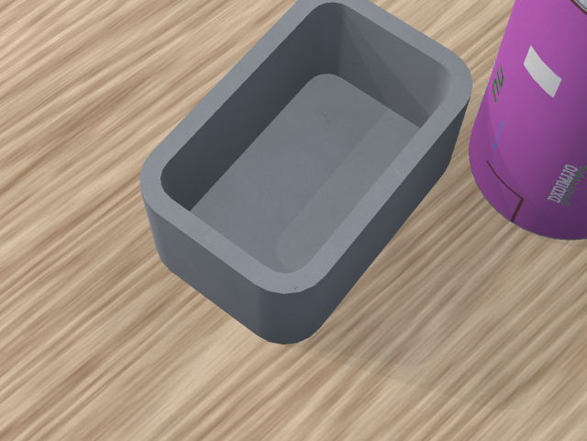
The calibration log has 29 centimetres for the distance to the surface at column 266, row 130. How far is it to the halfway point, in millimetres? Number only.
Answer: 145
